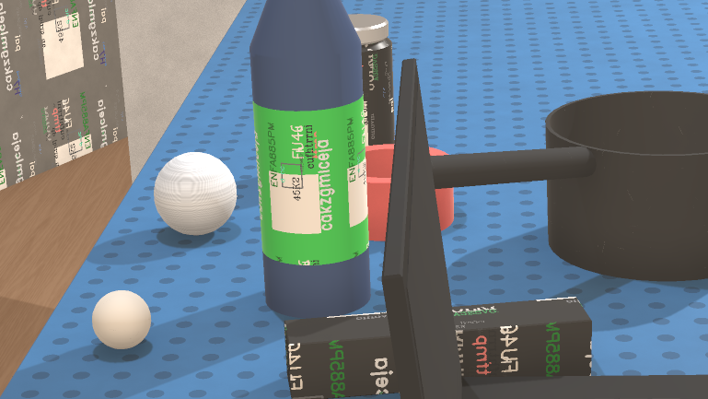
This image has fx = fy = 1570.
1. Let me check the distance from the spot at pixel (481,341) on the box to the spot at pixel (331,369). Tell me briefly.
Close to 9.4 centimetres.
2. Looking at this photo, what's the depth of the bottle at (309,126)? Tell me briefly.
Around 104.9 centimetres.
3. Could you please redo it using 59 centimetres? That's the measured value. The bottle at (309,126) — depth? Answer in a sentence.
I'll go with the given 59 centimetres.
